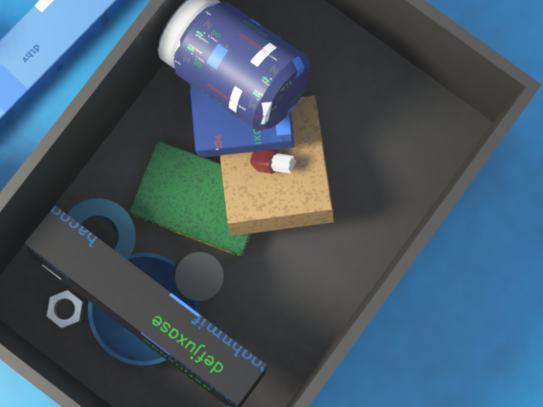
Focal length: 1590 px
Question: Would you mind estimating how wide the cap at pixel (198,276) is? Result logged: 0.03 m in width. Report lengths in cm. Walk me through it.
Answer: Physical span ≈ 3.0 cm (given)
There's nothing to calculate: the width is 3.0 cm.
